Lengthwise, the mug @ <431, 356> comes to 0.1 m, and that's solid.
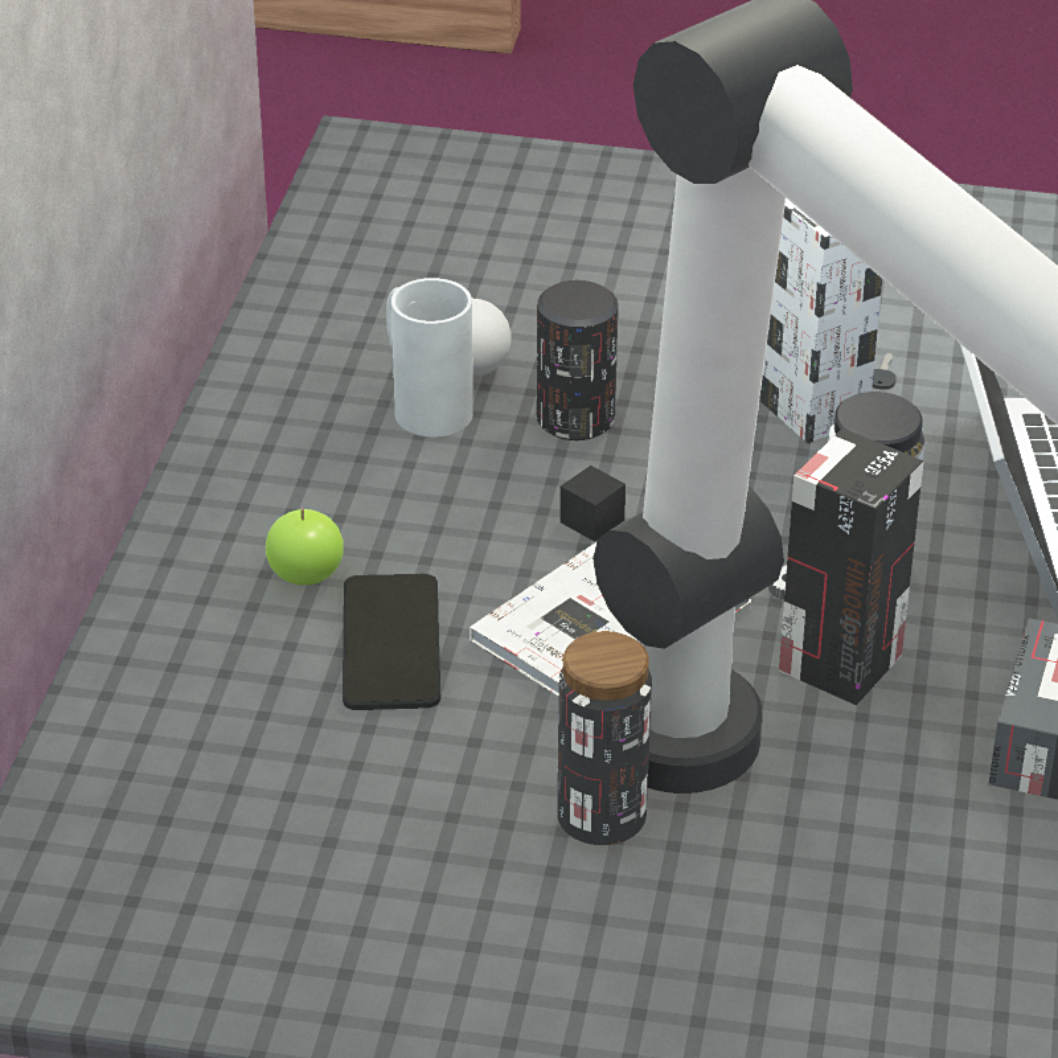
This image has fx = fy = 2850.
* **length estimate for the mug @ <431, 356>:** 0.1 m
